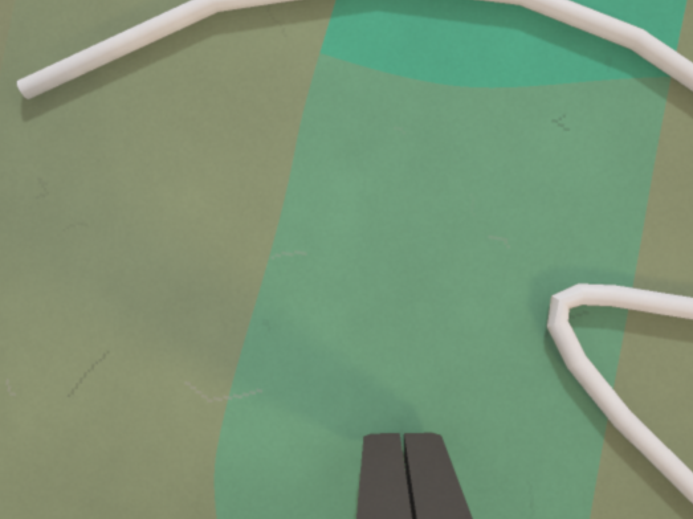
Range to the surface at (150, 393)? The surface at (150, 393) sits about 0.135 m away.
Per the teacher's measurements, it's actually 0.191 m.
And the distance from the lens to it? You said it's 0.191 m.
